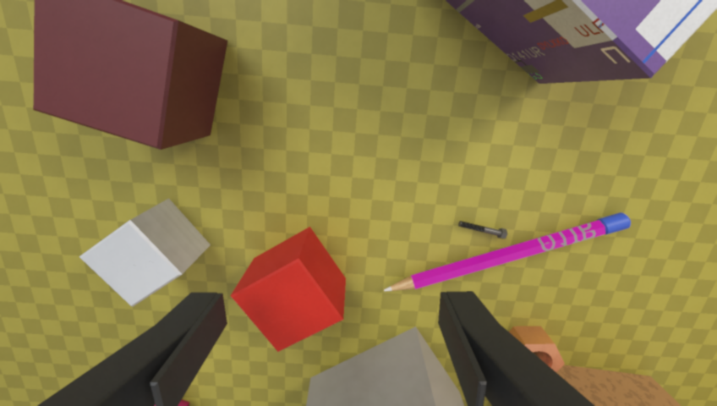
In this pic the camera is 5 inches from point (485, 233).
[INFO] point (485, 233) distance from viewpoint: 5 inches.
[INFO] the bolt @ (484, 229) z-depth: 5 inches.
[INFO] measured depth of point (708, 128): 5 inches.
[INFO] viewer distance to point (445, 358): 6 inches.
